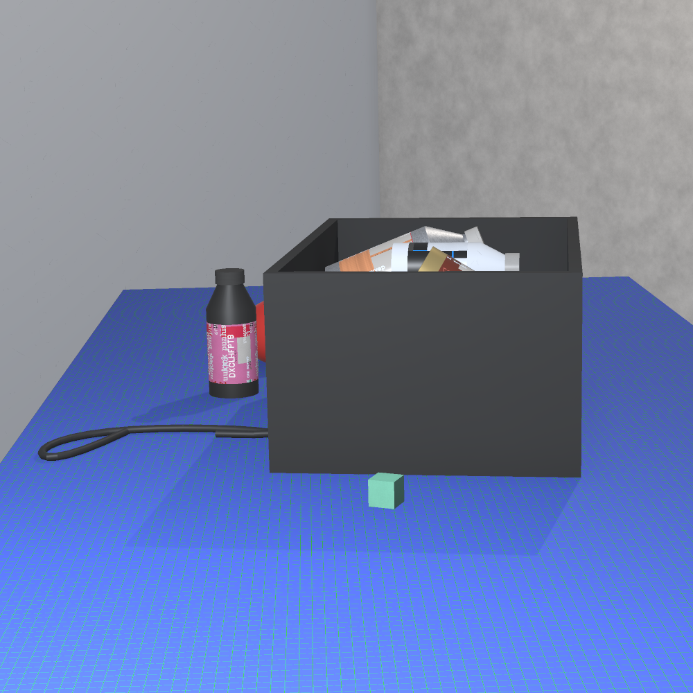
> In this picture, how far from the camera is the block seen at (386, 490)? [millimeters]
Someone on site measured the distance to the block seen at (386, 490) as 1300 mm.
1300 mm
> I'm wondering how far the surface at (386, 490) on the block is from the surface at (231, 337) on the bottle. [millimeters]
roughly 445 mm
